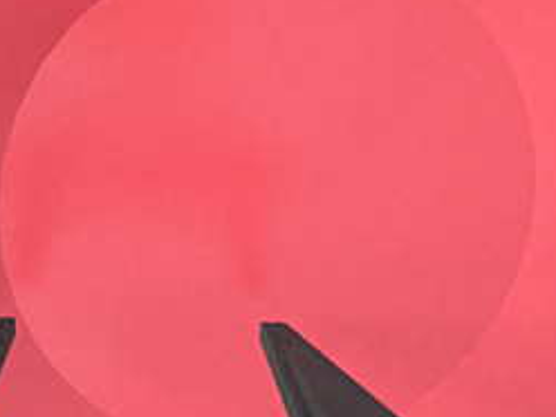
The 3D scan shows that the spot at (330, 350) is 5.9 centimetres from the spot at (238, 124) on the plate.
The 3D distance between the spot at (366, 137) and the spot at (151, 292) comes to 5.7 centimetres.
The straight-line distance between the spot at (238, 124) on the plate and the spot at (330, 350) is 5.9 centimetres.
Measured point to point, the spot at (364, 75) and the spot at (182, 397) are 8.4 centimetres apart.
